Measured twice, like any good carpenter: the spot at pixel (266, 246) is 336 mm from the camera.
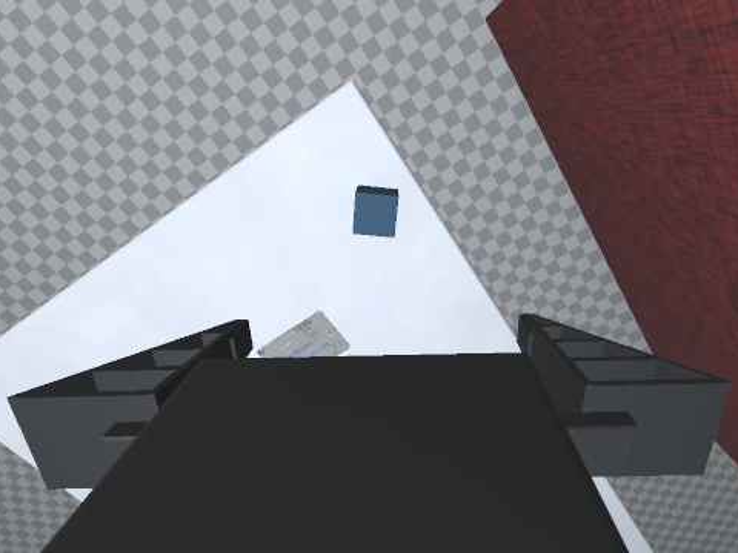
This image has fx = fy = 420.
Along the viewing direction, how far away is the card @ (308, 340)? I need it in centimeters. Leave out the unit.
36.4

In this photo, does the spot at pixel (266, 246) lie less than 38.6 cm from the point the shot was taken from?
yes

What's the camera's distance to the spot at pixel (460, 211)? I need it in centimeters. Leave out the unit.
90.6

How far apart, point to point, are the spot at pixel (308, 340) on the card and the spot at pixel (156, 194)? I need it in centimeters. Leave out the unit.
72.3

